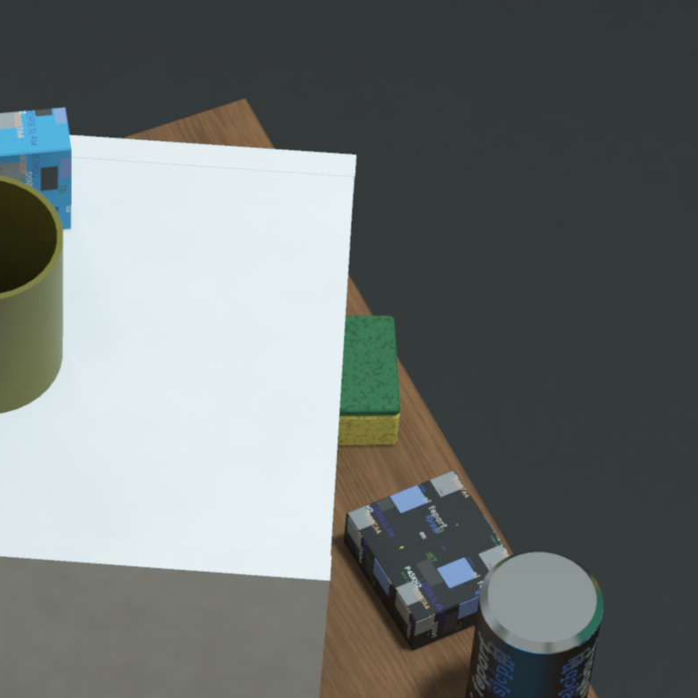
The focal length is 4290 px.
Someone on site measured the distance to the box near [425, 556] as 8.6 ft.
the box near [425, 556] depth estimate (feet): 8.6
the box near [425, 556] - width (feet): 0.3
